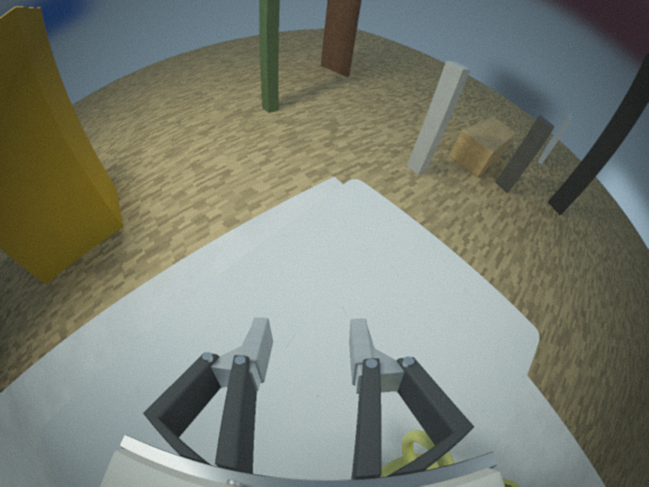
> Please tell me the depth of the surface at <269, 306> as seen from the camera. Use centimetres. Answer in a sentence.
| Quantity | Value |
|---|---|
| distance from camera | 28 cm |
The distance from the camera to the surface at <269, 306> is 28 cm.
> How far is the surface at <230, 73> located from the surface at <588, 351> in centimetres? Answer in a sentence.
The segment joining the surface at <230, 73> and the surface at <588, 351> has a length of 438.1 cm.
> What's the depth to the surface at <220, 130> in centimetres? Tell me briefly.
The surface at <220, 130> sits 174 cm from the camera.
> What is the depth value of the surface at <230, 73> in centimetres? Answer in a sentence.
Along the camera's viewing axis, the surface at <230, 73> is 245.8 cm out.
